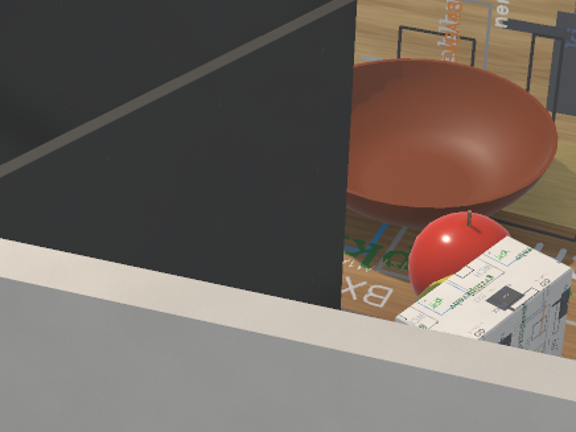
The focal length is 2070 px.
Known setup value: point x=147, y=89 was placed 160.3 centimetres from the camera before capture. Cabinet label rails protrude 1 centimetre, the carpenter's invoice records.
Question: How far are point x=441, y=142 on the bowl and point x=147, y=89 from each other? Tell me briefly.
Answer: 27.9 centimetres

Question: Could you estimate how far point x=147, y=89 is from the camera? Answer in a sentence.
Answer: You said it's 160.3 centimetres.

